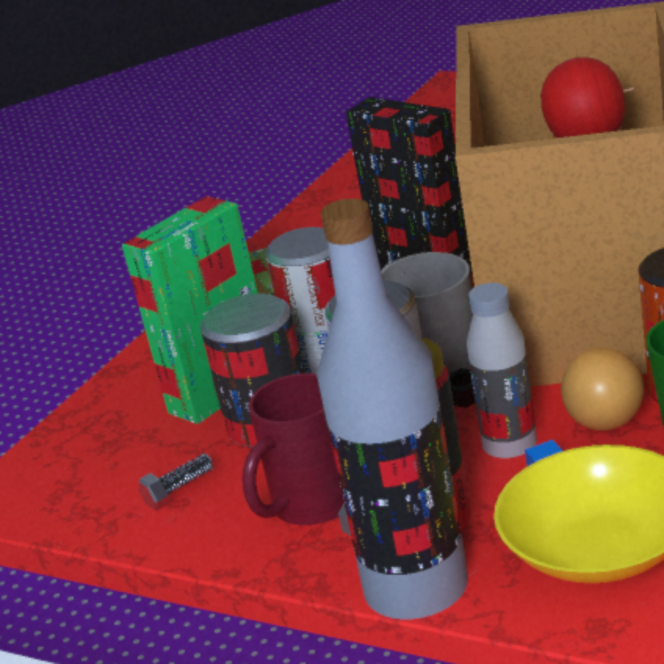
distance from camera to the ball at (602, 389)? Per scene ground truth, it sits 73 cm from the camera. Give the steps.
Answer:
Distance ≈ 73.0 cm, as given
Answer: 73.0 cm
